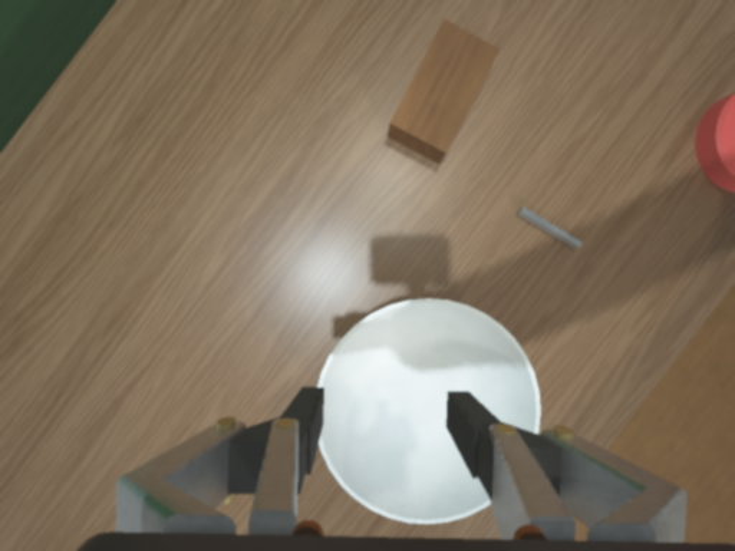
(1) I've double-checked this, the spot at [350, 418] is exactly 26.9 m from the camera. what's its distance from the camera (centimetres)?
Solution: 26.9 m can't be right. It looks like about 26.9 cm.
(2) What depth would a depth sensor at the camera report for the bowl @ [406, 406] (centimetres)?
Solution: Roughly 28.5 cm
